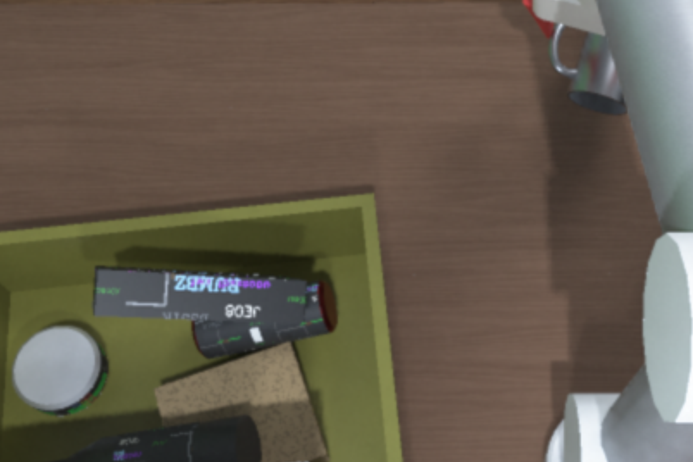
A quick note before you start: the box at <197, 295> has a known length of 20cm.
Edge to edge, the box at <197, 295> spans 5cm.
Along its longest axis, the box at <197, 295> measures 20cm.
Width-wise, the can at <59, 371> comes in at 11cm.
